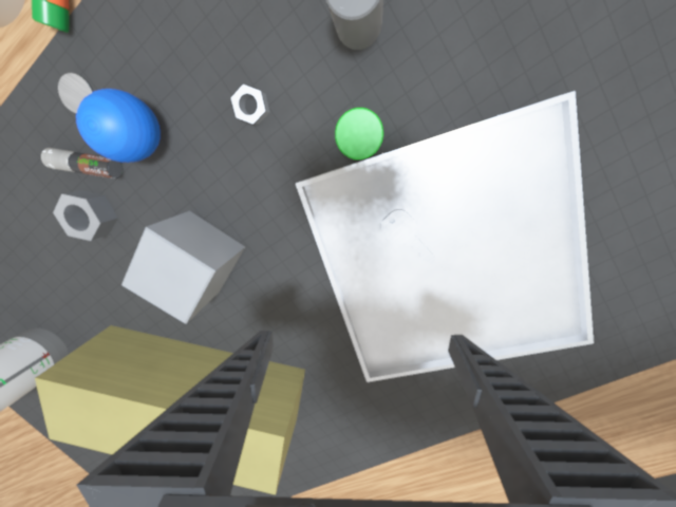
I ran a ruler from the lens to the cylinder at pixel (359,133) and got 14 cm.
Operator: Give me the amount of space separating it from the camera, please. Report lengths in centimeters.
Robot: 14
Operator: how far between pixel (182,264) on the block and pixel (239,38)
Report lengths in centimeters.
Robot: 11.4
